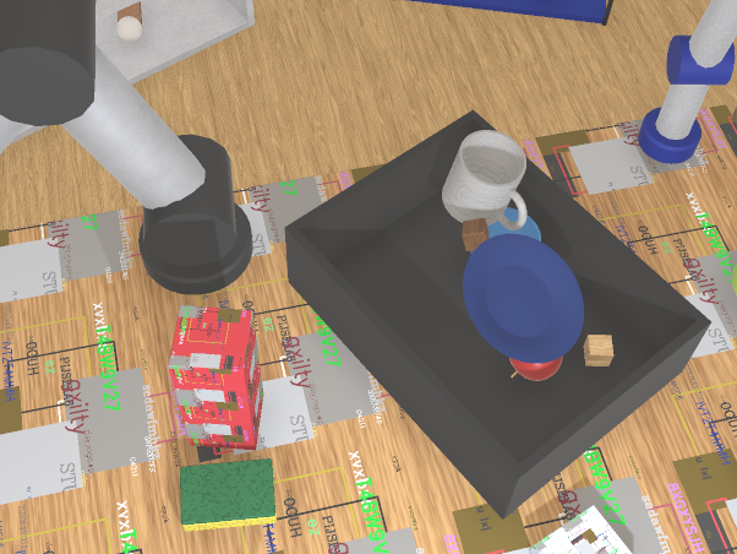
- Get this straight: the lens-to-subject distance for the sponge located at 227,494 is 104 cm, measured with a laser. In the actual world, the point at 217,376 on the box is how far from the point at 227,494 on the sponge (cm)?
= 15
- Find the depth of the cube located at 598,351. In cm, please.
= 113.6
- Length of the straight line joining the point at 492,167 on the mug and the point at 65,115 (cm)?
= 47.5
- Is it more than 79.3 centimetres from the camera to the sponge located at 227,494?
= yes
